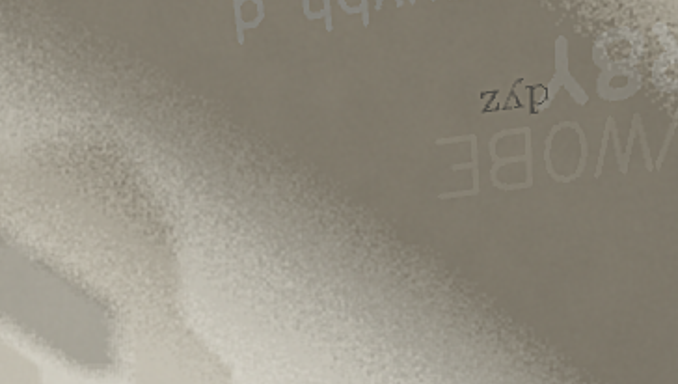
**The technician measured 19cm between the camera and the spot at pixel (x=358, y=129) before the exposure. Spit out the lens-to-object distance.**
The depth is 19cm.

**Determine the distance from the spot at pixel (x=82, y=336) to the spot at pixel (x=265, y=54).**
8cm

